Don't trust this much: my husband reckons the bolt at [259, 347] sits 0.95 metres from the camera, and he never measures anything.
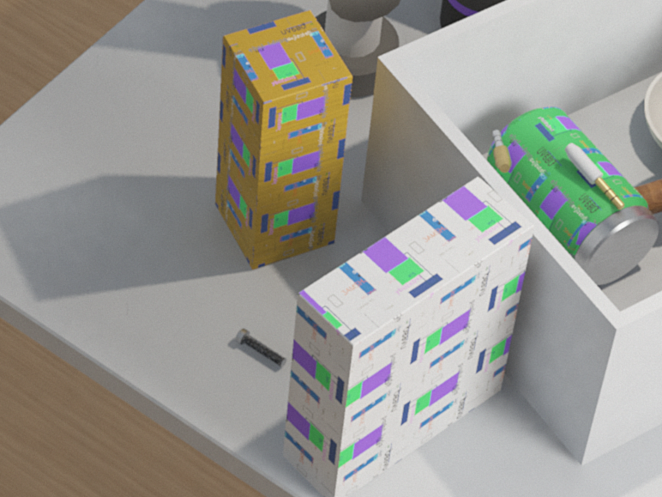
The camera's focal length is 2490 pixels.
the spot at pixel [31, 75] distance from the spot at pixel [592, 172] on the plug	1.48 metres
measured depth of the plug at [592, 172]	1.94 metres
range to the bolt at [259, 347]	1.92 metres
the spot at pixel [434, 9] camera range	2.17 metres
